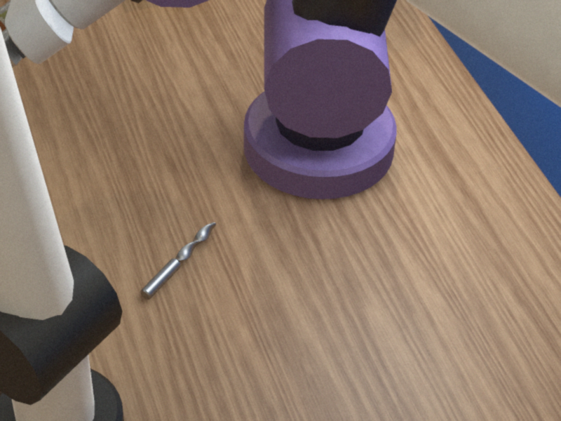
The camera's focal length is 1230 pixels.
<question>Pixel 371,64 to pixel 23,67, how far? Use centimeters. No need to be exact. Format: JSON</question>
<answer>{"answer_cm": 40}</answer>
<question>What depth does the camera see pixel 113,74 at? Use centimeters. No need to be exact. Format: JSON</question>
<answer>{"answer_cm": 122}</answer>
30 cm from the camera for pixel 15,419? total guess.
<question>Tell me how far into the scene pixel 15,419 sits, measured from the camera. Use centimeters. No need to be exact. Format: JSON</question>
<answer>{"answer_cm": 88}</answer>
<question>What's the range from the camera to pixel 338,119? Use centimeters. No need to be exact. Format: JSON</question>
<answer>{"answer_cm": 105}</answer>
